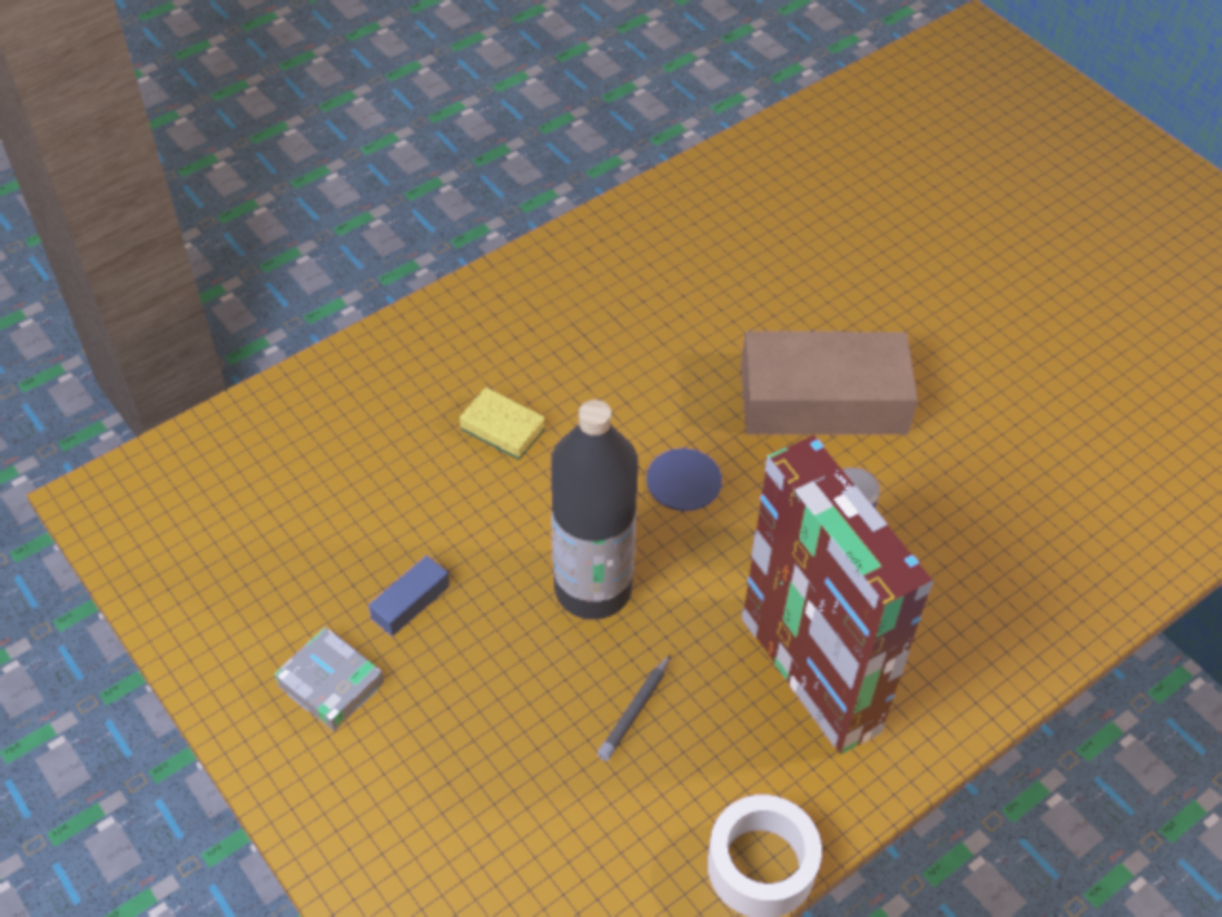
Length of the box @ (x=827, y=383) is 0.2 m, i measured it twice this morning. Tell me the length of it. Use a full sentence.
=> The overall length of the box @ (x=827, y=383) works out to 0.2 m.
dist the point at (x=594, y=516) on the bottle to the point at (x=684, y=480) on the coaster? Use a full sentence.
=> The distance from the point at (x=594, y=516) on the bottle to the point at (x=684, y=480) on the coaster is 0.29 m.
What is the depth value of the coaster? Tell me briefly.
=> The depth of the coaster is 1.81 m.
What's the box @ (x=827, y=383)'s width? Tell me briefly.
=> The box @ (x=827, y=383) measures 0.12 m across.
